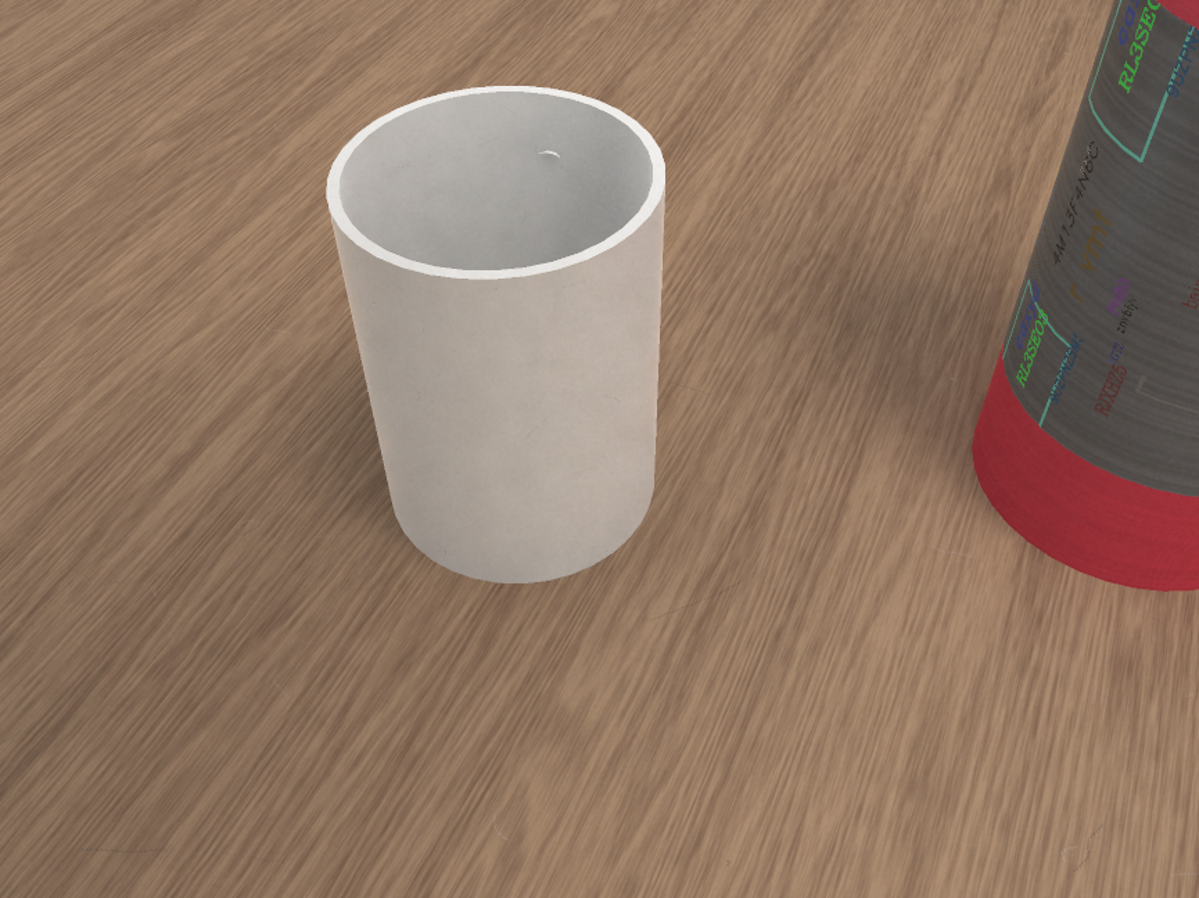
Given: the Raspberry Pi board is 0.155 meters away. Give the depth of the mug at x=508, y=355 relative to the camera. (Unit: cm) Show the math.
Actual size ≈ 7.6 cm
Endpoints: (356, 334), (659, 334)
Apparent size = 659 − 356 = 303 px
Focal length ≈ 1140 px
Distance = focal length × actual size / apparent size = 1140 × 7.6 / 303 = 28.6 cm
